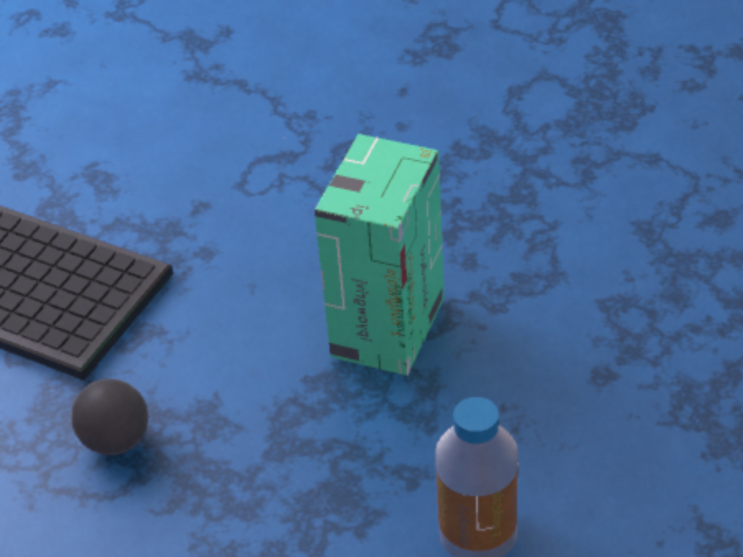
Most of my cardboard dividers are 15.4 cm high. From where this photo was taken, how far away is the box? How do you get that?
Actual size ≈ 18.0 cm
Endpoints: (375, 136), (383, 369)
Size in pixels = √((383 - 375)² + (369 - 136)²) = 233 px
Focal length ≈ 1750 px
Distance from the camera = focal length · actual size / size in pixels = 1750 · 18.0 / 233 = 135.2 cm
